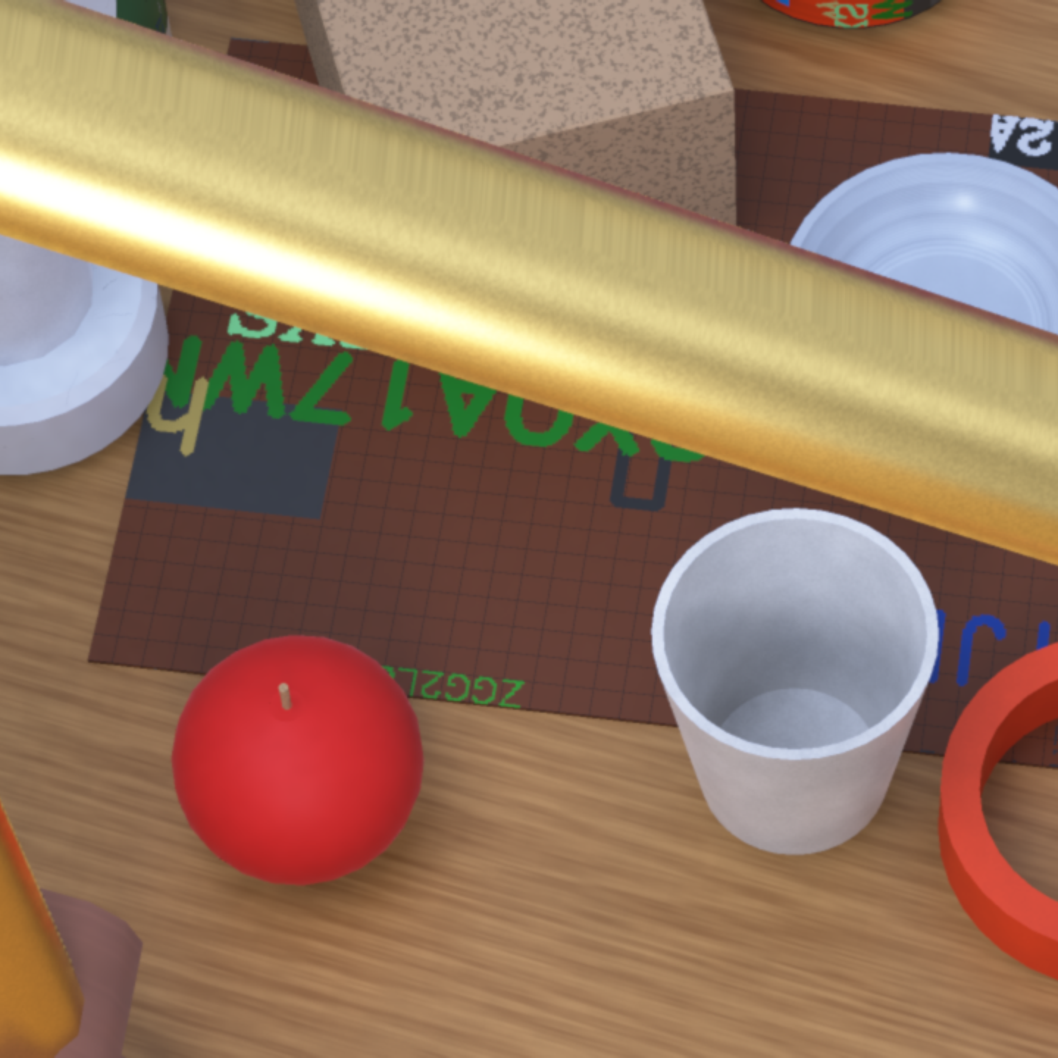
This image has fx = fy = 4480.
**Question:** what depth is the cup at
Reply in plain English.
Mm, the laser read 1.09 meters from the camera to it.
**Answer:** 1.09 meters from the camera.

